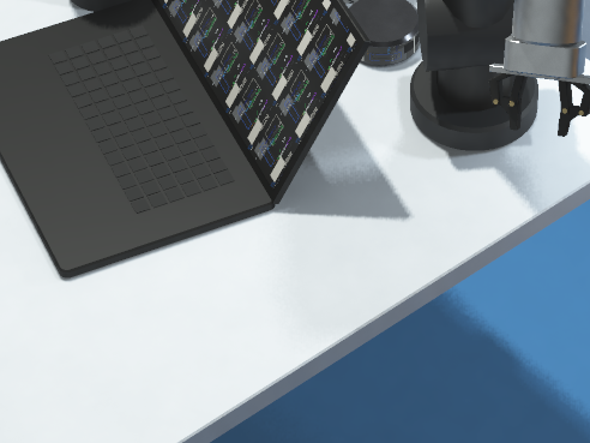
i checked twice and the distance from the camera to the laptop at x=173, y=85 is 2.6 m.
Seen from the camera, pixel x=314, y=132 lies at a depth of 2.46 m.
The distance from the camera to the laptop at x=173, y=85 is 2.6 m.
